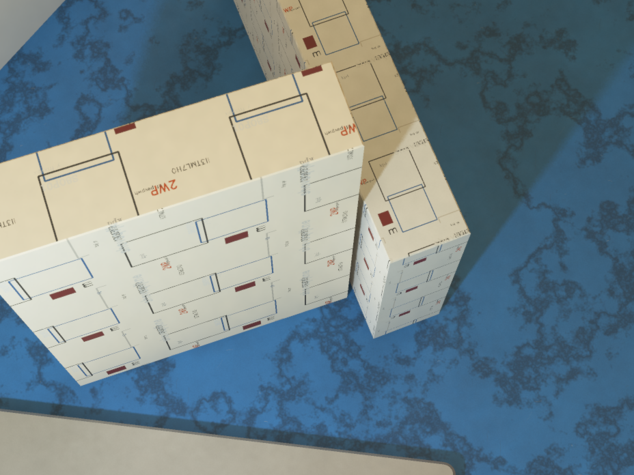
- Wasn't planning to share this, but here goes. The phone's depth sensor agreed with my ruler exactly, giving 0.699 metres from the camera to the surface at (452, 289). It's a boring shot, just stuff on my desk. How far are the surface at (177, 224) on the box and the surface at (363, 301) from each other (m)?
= 0.2
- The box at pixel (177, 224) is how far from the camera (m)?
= 0.496
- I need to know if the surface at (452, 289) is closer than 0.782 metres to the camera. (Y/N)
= Y
